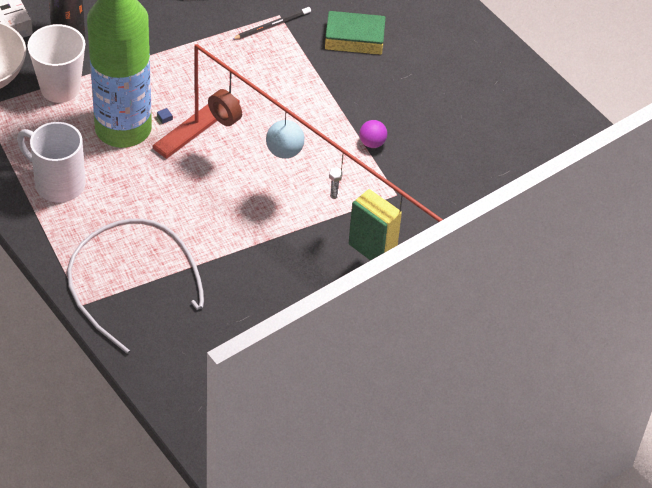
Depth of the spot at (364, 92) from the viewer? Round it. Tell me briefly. 9 feet from the camera.
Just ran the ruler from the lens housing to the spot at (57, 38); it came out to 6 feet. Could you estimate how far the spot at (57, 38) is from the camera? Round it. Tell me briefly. 6 feet from the camera.
